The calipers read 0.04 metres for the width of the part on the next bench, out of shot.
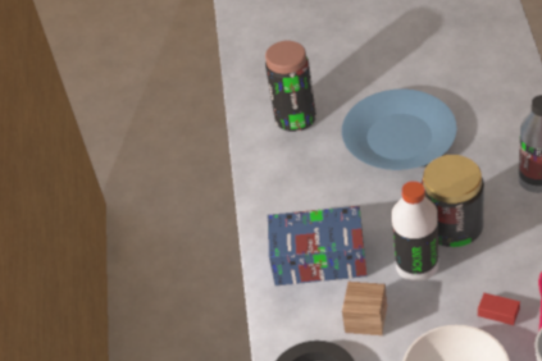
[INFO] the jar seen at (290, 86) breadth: 0.06 metres
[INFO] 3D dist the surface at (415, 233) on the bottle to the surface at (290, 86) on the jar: 0.35 metres
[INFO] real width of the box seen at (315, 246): 0.13 metres
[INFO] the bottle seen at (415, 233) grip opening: 0.06 metres
